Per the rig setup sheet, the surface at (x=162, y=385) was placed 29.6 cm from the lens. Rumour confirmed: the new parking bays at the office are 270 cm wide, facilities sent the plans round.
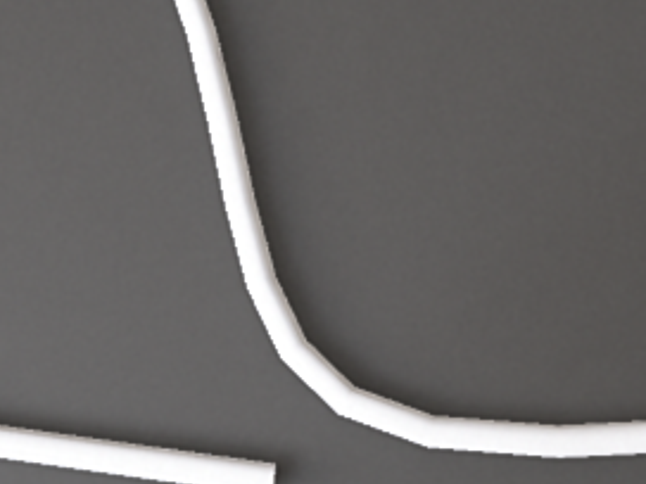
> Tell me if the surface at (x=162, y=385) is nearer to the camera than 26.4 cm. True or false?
False.
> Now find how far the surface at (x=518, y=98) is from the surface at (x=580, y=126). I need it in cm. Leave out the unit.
1.8
